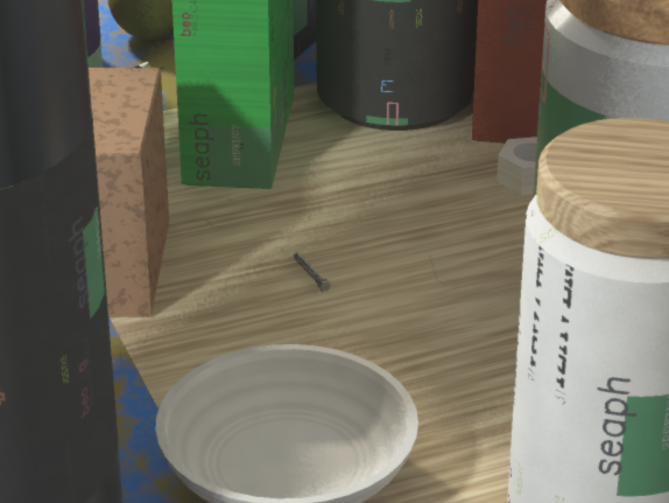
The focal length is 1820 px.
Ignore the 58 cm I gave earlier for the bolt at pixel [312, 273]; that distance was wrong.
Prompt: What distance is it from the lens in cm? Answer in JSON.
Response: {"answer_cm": 71.6}

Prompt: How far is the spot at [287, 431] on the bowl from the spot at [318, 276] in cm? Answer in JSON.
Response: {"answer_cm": 10}

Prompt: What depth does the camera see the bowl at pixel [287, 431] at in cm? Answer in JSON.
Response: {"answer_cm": 62.9}

